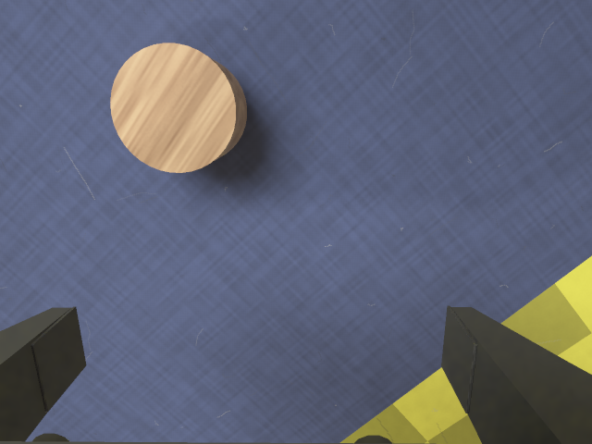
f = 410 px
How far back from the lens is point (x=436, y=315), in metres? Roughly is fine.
0.16 m.
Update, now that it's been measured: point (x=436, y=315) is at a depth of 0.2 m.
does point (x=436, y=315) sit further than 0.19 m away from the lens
Yes.
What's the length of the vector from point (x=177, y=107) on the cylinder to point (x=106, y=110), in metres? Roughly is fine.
0.05 m.
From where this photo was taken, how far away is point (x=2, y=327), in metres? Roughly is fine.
0.2 m.
